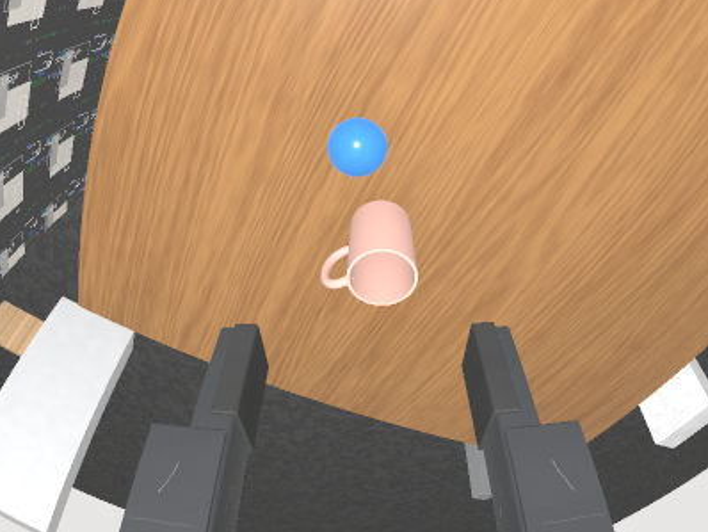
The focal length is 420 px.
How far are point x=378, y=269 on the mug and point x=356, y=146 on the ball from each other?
0.152 meters
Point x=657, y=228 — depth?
0.46 meters
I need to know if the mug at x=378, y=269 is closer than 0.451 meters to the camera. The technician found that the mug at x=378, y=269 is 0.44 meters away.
yes
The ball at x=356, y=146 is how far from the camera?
0.345 meters
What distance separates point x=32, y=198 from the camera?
0.53 meters
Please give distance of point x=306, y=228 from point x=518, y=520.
0.4 meters
